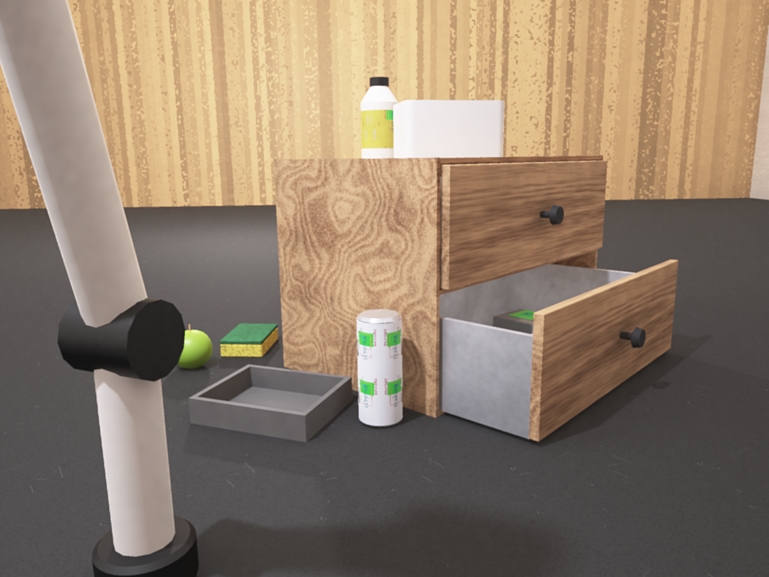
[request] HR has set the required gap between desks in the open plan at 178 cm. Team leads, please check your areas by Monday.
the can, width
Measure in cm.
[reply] 5 cm.
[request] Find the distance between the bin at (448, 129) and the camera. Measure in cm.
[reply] 82 cm.
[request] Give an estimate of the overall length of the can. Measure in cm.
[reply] 14 cm.
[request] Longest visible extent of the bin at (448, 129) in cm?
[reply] 15 cm.
